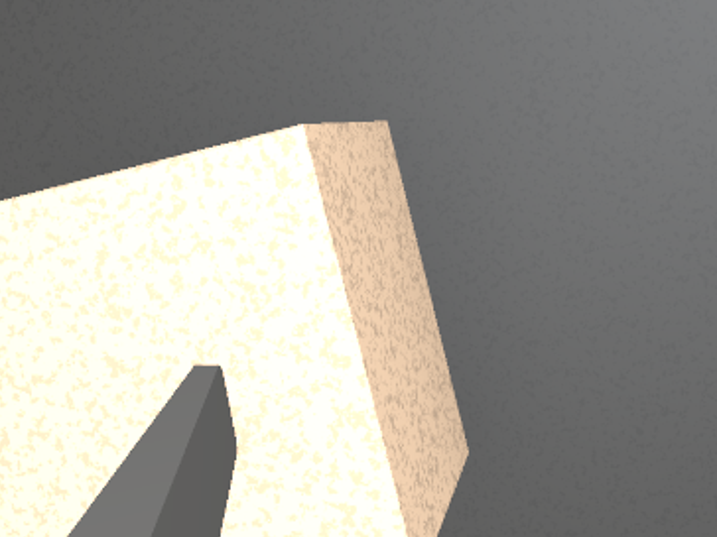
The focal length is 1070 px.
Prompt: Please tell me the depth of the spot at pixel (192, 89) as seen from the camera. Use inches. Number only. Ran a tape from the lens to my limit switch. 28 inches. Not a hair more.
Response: 14

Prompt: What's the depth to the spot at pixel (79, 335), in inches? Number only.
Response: 10

